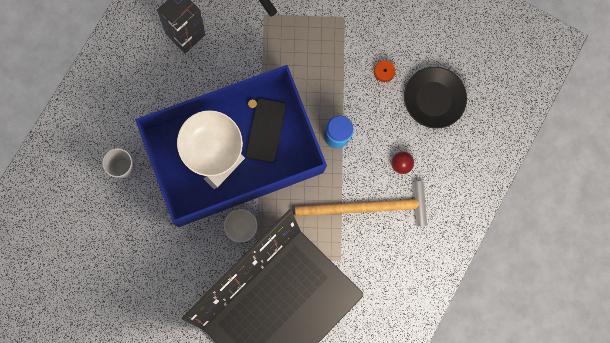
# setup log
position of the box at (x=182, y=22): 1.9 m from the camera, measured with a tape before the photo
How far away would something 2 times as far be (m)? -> That comes to 3.8 m.
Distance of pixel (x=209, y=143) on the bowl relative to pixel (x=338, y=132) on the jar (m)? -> Straight line: 0.31 m.
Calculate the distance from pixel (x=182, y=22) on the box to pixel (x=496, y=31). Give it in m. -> Straight line: 0.82 m.
